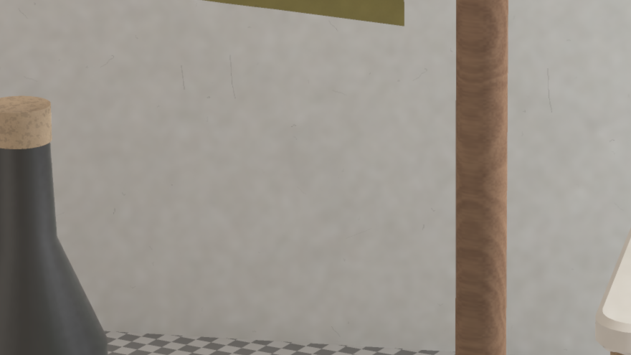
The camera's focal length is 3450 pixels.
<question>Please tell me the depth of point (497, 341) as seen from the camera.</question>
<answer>about 5.6 ft</answer>
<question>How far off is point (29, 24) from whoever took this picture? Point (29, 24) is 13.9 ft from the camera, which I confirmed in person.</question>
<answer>13.9 ft</answer>
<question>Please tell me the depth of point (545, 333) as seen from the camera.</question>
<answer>about 13.8 ft</answer>
